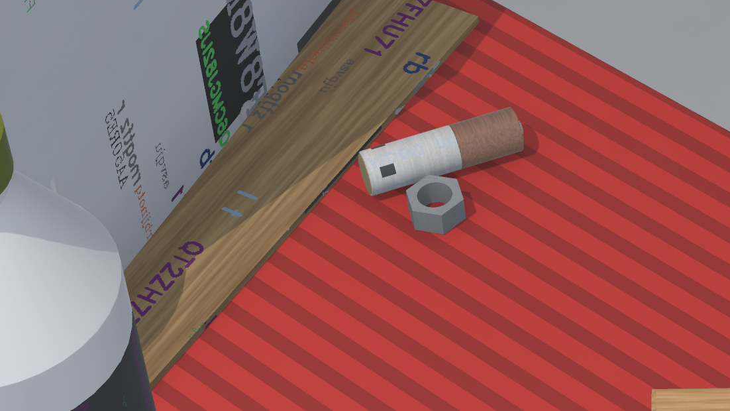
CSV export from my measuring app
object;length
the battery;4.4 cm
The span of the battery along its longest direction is 4.4 cm.
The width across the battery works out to 1.2 cm.
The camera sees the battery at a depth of 80.4 cm.
